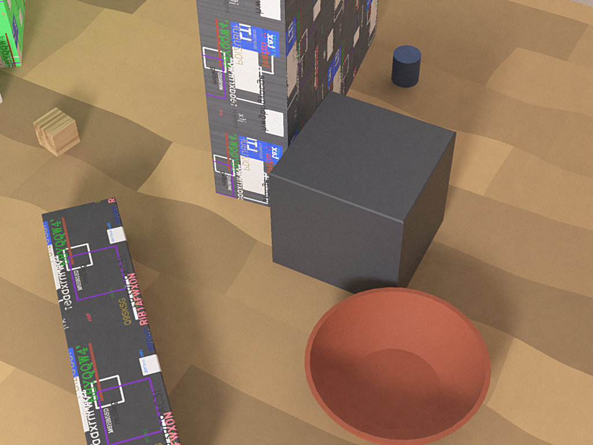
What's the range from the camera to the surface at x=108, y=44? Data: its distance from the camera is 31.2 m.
It looks closer to 31.2 inches, so I'd double-check that 31.2 m.
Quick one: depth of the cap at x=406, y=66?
29.1 inches.
